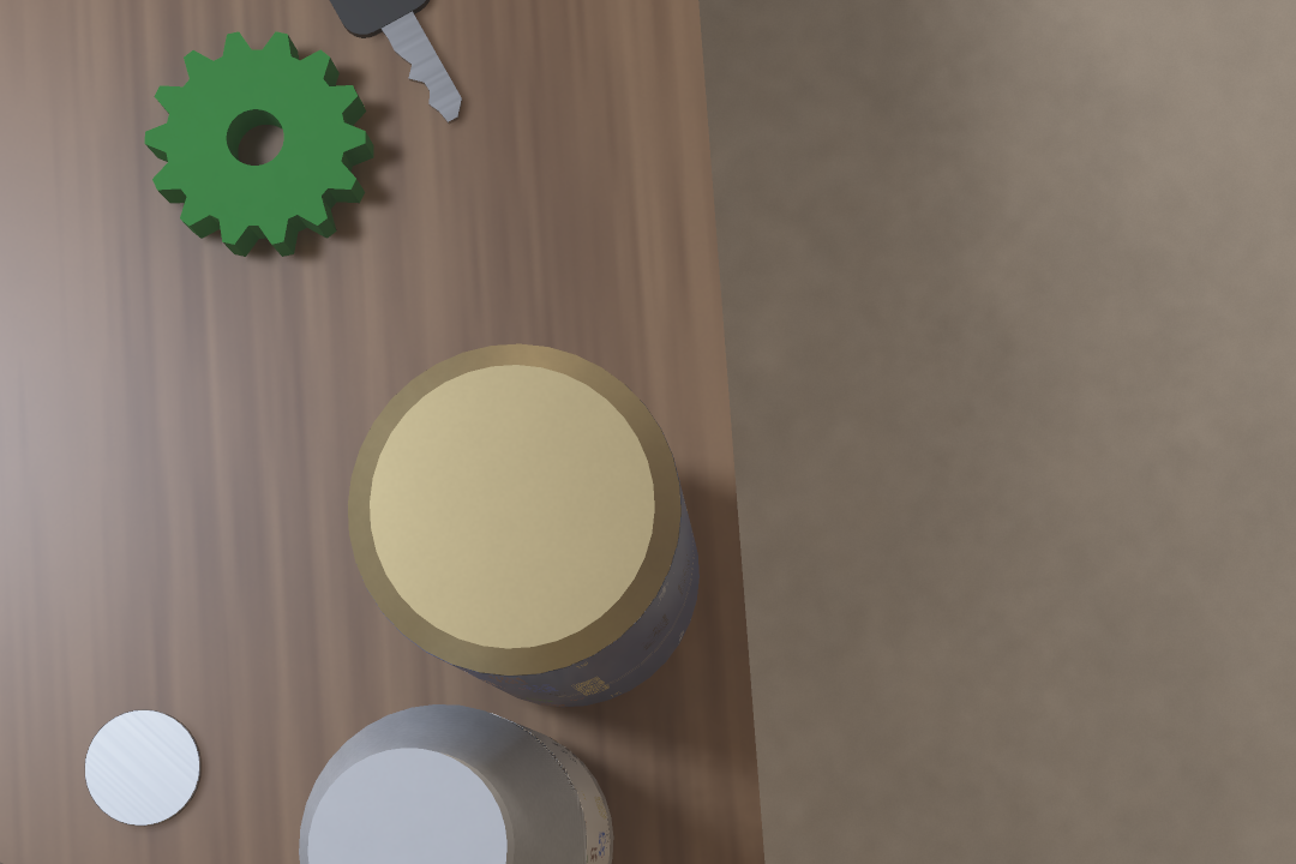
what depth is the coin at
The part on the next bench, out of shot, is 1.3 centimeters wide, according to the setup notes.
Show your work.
Real size ≈ 2.3 cm
Edge pixels: (84, 768), (201, 768)
Size in the image = 201 − 84 = 117 px
Focal length ≈ 2990 px
Depth = focal length × real size / size in the image = 2990 × 2.3 / 117 = 58.8 cm
